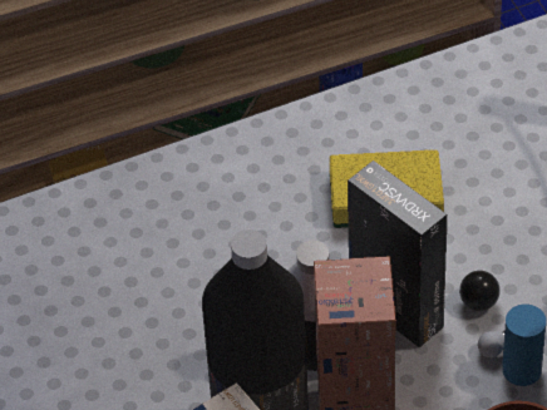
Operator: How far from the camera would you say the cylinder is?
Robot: 2.25 meters
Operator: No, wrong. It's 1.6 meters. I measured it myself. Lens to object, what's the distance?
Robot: 1.6 meters
